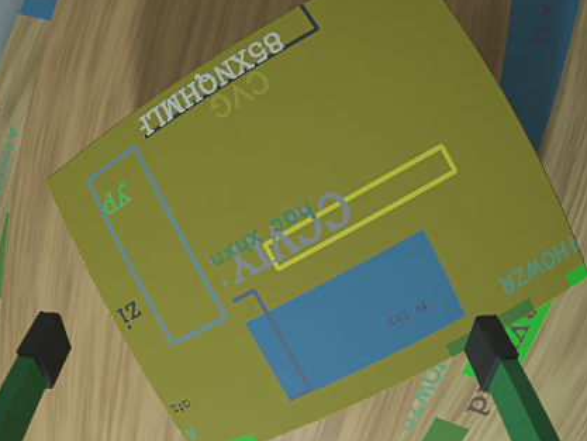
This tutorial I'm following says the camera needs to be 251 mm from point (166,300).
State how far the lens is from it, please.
170 mm

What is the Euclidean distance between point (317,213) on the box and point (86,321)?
197 mm

